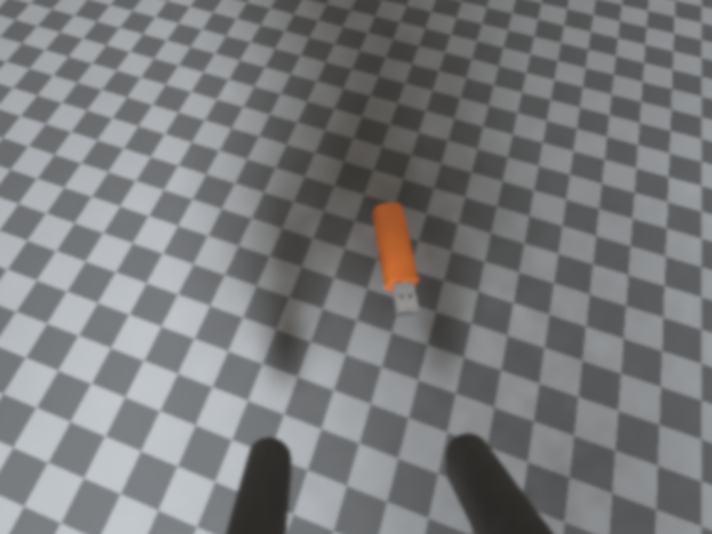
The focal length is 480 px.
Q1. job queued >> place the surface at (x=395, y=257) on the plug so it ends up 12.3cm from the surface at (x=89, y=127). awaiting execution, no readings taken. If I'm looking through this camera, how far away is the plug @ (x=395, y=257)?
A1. Roughly 19.5cm

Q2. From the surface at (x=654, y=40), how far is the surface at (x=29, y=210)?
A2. Roughly 33.5cm

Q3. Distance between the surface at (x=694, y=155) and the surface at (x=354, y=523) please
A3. Roughly 22.9cm

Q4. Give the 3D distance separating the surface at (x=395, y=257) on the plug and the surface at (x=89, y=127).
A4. Roughly 16.3cm

